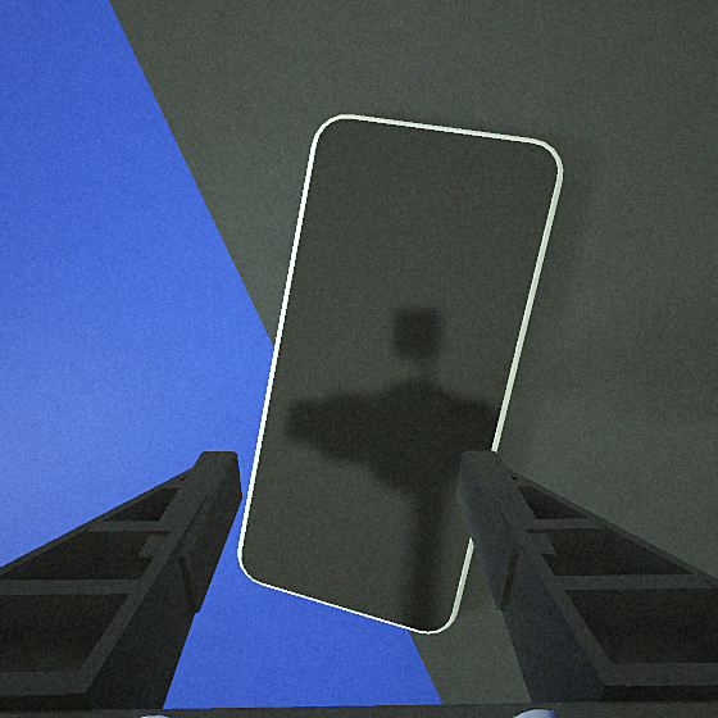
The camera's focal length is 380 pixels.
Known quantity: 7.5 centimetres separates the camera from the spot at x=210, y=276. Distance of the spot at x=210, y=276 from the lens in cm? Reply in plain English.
That's 7.5 centimetres.
